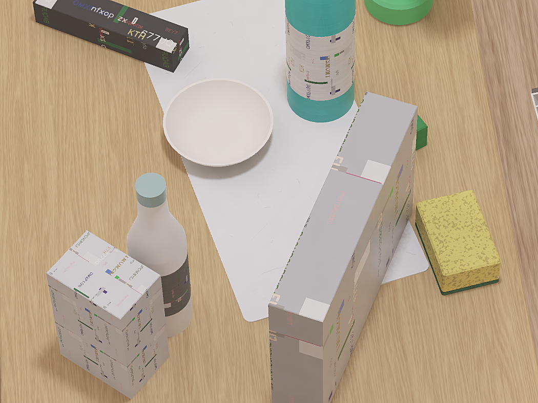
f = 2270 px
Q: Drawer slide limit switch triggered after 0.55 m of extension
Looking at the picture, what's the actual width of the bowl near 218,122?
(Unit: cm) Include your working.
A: Depth ≈ 251.1 cm
Edges: (163, 122), (273, 122)
Size in pixels = 273 - 163 = 110 px
Actual size = depth × size in pixels / focal length = 251.1 × 110 / 2270 = 12.2 cm
